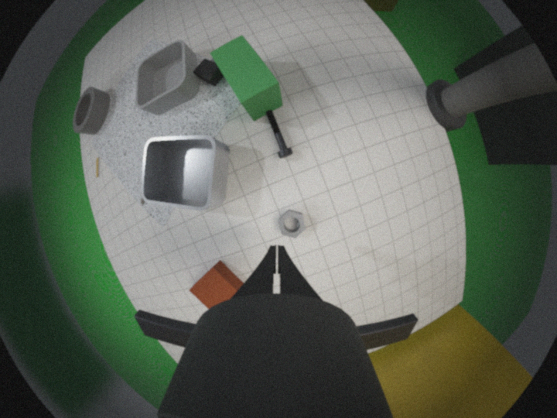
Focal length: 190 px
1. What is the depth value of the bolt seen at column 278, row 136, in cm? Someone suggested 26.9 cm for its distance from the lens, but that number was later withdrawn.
22.6
